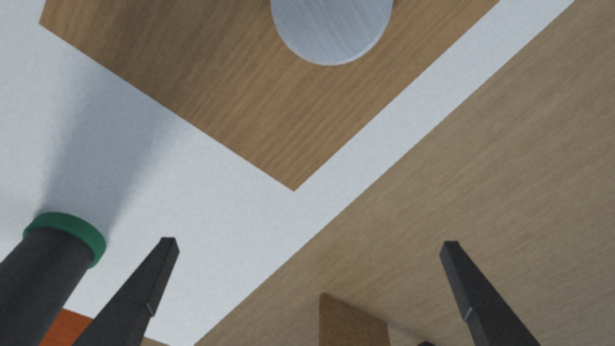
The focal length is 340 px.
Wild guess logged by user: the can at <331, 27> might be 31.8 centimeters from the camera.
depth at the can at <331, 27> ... 24.1 centimeters.
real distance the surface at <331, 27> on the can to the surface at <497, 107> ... 124.9 centimeters.
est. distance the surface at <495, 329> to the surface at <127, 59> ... 32.3 centimeters.
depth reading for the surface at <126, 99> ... 31.9 centimeters.
